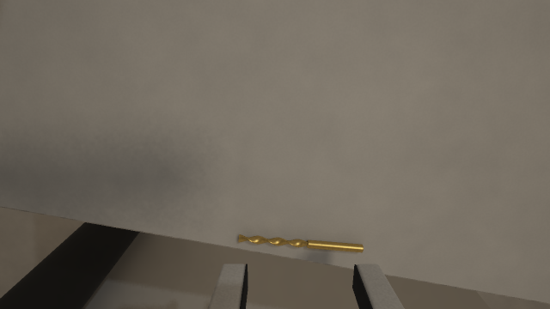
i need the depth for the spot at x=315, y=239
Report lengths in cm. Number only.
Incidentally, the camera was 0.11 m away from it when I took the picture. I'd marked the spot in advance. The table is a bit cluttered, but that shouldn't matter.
11
